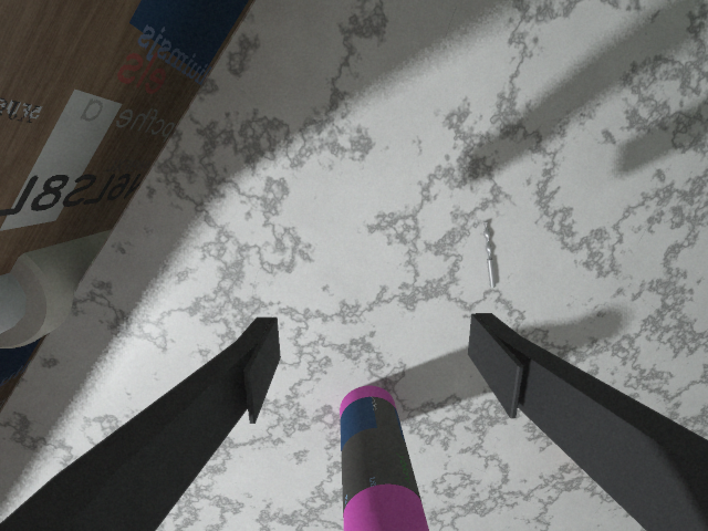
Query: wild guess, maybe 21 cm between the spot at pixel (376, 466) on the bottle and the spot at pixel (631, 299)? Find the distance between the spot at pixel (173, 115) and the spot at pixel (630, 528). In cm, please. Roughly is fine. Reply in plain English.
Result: The direct distance between the spot at pixel (173, 115) and the spot at pixel (630, 528) works out to 66 cm.
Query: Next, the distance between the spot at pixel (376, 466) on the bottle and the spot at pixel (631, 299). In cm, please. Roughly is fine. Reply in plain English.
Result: The segment joining the spot at pixel (376, 466) on the bottle and the spot at pixel (631, 299) has a length of 27 cm.
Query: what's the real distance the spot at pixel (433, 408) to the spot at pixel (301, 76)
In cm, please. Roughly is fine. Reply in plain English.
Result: The direct distance between the spot at pixel (433, 408) and the spot at pixel (301, 76) works out to 30 cm.
